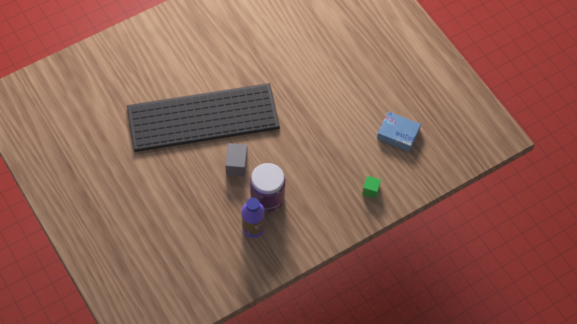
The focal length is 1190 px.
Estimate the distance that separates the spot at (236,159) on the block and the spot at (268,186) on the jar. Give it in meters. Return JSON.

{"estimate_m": 0.14}

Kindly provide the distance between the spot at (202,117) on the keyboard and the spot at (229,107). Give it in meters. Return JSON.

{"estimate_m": 0.07}

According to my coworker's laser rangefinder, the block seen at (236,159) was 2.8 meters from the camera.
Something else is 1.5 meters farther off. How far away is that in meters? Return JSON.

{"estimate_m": 4.3}

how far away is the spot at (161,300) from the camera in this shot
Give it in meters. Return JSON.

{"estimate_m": 2.67}

